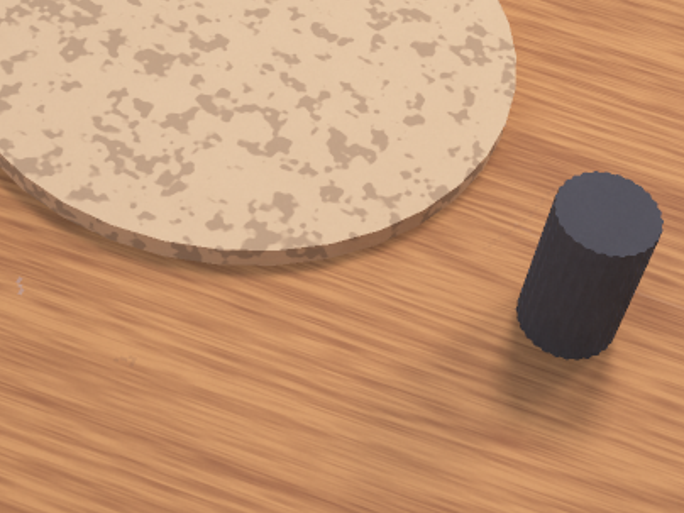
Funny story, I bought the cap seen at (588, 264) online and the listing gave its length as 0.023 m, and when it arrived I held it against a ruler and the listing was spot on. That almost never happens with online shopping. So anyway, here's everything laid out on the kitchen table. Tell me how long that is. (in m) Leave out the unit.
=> 0.023
